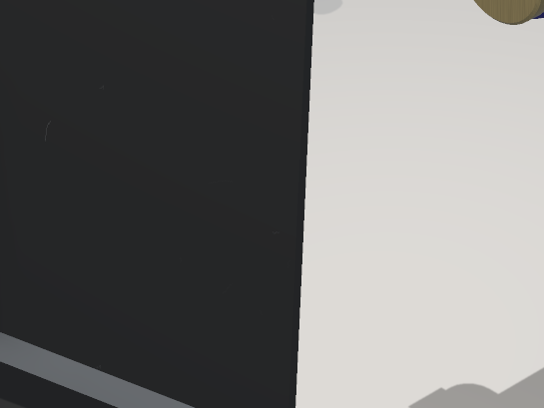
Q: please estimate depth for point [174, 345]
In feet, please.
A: Roughly 7 feet.
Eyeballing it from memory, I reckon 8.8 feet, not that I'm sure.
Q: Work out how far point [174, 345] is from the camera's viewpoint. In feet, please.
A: Roughly 7 feet.
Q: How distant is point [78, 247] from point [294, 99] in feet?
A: Roughly 0.7 feet.
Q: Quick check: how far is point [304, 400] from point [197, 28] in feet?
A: Roughly 1.3 feet.
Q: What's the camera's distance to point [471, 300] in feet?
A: Roughly 8 feet.
